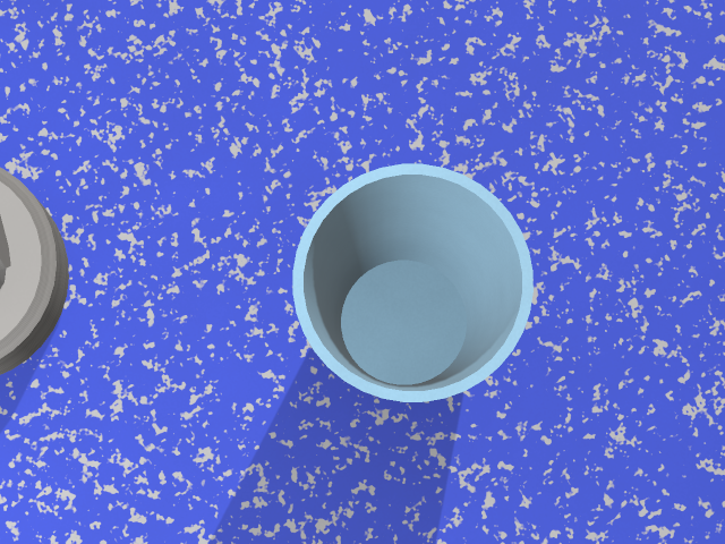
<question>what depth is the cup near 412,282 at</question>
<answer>0.629 m</answer>
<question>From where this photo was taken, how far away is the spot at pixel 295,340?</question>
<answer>0.63 m</answer>
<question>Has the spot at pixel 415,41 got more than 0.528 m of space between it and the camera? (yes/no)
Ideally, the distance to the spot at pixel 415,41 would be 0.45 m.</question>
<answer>Yes</answer>
